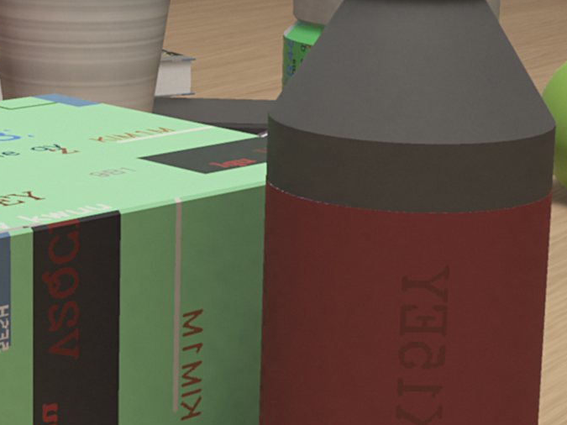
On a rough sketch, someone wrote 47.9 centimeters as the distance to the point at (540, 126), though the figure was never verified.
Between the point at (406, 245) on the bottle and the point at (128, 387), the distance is 7.6 centimeters.
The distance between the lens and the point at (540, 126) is 37.9 centimeters.
